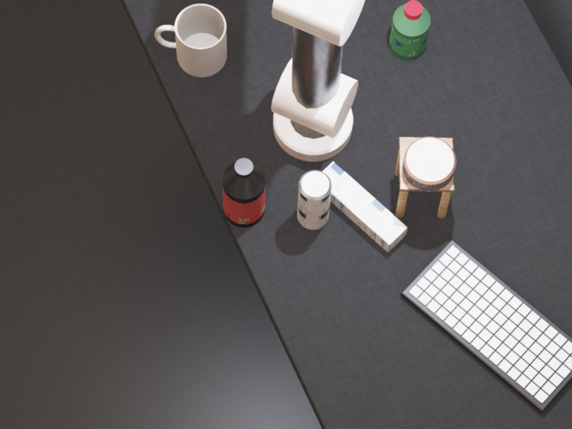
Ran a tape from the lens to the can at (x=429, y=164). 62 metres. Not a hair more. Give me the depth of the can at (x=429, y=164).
It looks closer to 3.1 metres, so I'd double-check that 62 metres.
